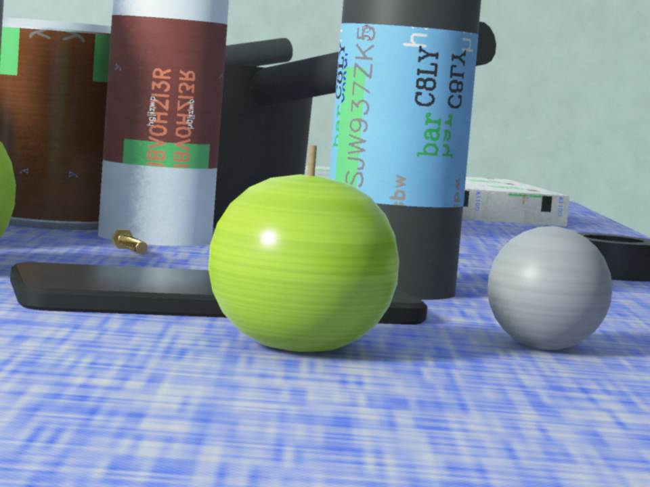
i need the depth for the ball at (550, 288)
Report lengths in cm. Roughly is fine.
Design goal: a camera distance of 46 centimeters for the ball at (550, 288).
54 centimeters
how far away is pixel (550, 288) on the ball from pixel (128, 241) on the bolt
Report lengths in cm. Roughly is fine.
27 centimeters
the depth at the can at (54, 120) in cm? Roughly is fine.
82 centimeters
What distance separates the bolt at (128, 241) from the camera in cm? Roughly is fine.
75 centimeters
